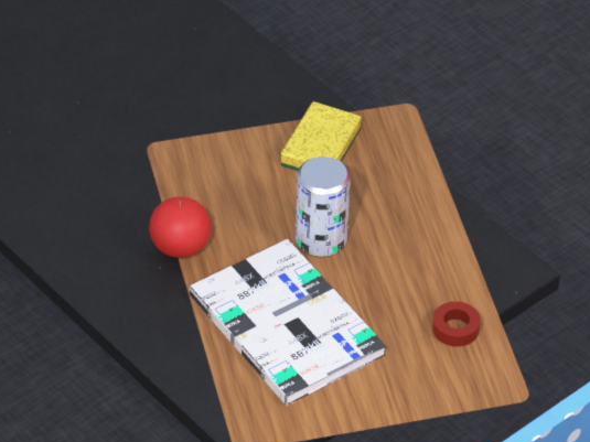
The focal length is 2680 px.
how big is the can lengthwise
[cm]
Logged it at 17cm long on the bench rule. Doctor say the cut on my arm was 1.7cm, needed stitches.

17cm.

